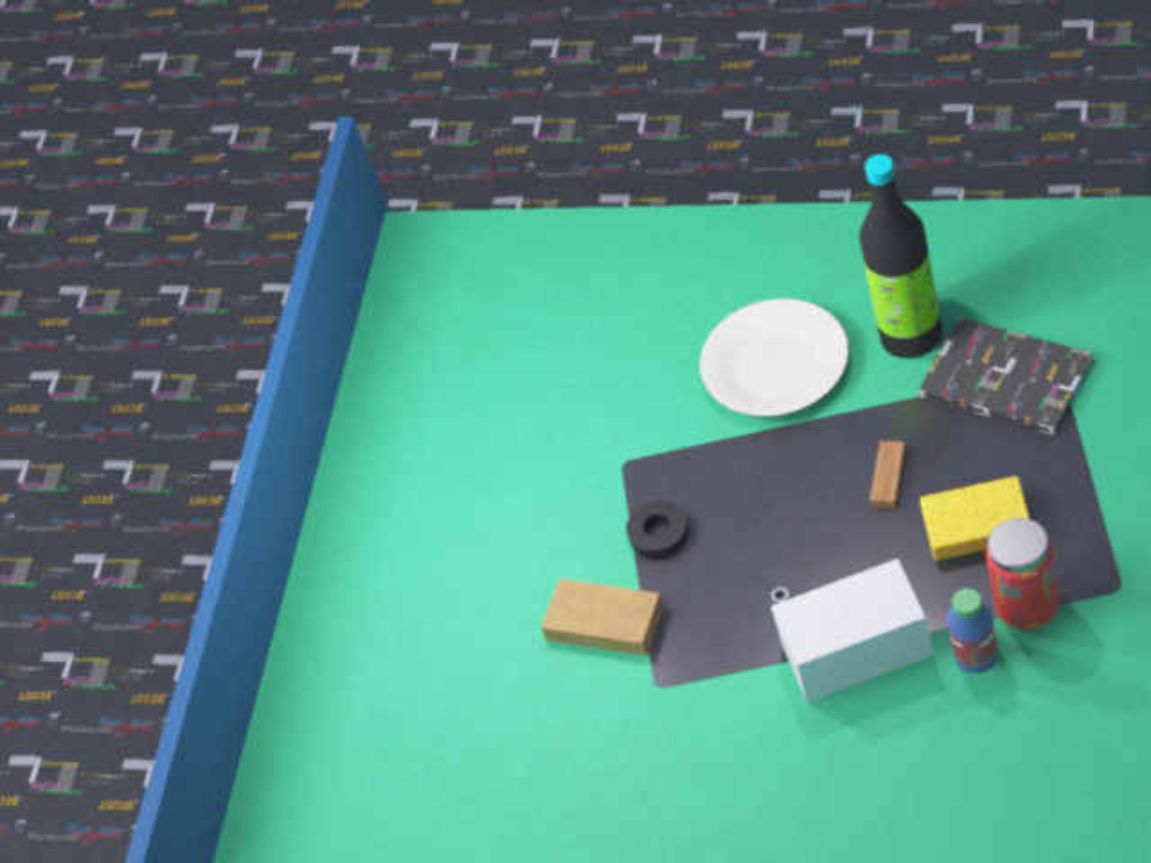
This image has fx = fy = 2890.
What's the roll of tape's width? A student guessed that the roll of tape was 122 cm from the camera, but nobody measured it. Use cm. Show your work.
Depth ≈ 334.7 cm
Opposite edges: (626, 529), (687, 529)
Size in the image = 687 − 626 = 61 px
Real size = depth × size in the image / focal length = 334.7 × 61 / 2890 = 7.1 cm
